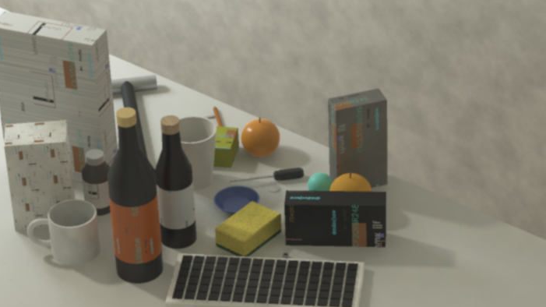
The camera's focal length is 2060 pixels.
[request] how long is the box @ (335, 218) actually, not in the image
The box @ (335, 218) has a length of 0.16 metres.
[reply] 0.16 metres.
